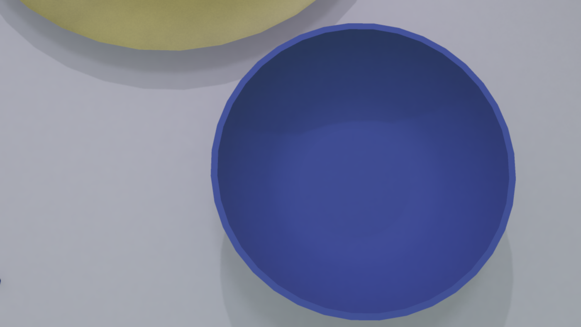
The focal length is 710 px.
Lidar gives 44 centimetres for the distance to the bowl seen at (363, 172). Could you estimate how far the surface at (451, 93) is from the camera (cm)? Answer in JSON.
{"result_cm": 41.9}
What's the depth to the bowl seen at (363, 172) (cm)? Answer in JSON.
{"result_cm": 44}
